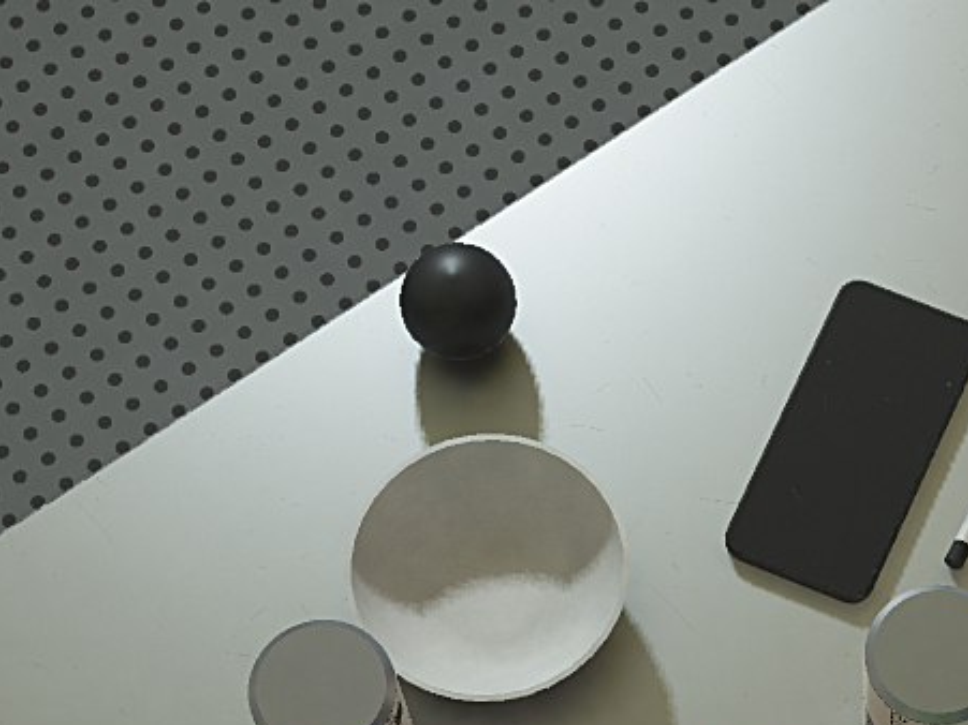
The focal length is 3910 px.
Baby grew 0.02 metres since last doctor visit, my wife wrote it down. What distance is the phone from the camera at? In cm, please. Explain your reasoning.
True size ~ 7.6 cm
Endpoints: (784, 408), (926, 473)
Size in pixels = sqrt((926 - 784)**2 + (473 - 408)**2) = 156 px
Depth = focal length * true size / size in pixels = 3910 * 7.6 / 156 = 190.5 cm
